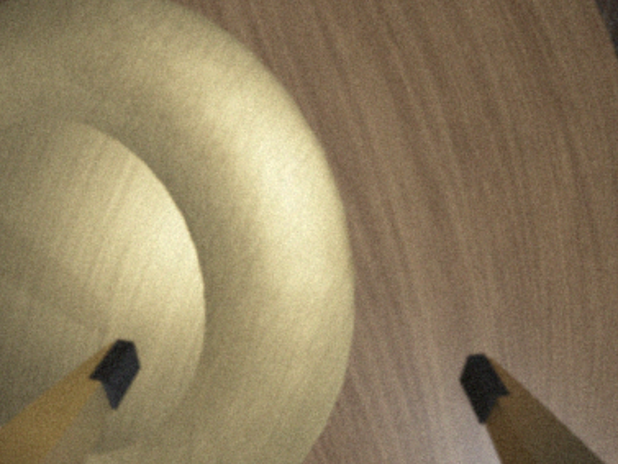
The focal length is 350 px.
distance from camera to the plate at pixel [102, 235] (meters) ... 0.107
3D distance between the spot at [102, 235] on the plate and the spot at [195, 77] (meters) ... 0.062
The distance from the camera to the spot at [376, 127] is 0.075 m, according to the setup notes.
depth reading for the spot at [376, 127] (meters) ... 0.075
